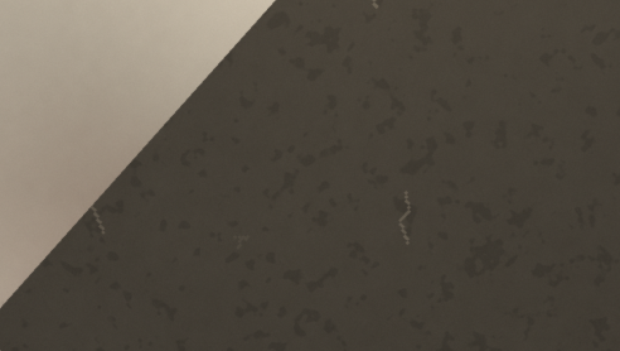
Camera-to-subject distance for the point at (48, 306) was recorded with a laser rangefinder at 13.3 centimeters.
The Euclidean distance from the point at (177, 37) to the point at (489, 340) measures 8.2 centimeters.
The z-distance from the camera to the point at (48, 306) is 13.3 centimeters.
